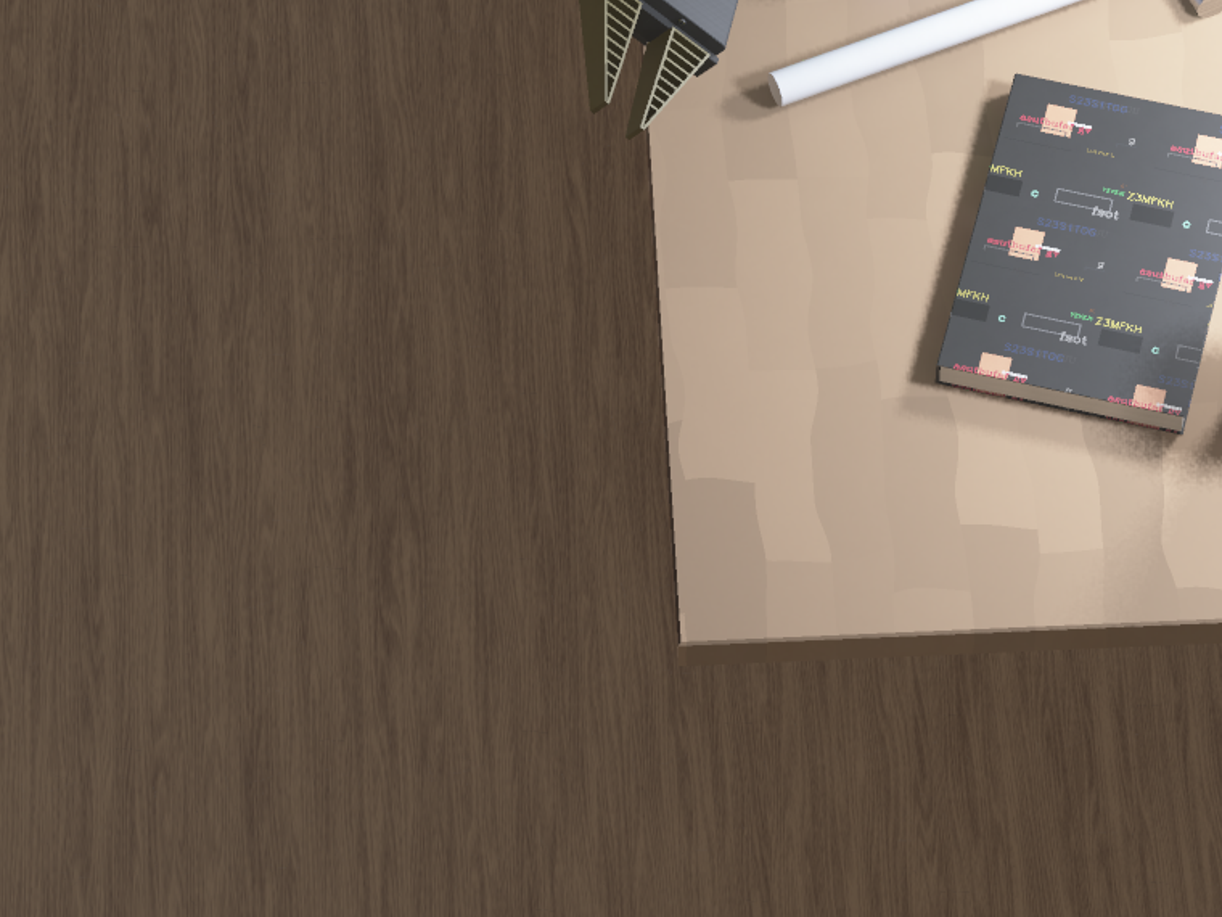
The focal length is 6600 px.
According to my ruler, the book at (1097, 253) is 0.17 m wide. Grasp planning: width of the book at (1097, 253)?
Measured across, the book at (1097, 253) comes to 0.17 m.
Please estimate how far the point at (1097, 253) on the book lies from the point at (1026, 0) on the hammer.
The distance from the point at (1097, 253) on the book to the point at (1026, 0) on the hammer is 0.21 m.
